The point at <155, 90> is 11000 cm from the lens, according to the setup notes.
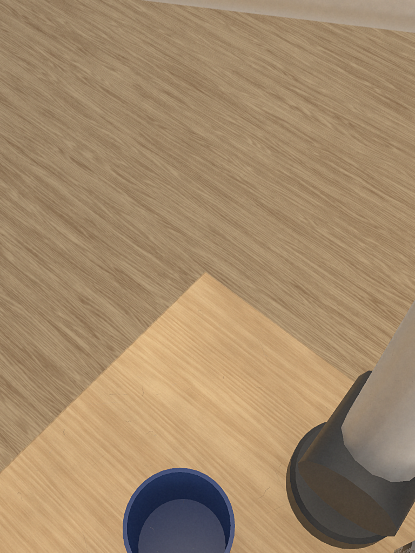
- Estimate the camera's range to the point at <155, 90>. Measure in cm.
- Roughly 205.6 cm. The 11000 cm figure must have the wrong number or unit.
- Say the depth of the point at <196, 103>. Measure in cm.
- Approximately 202.6 cm.
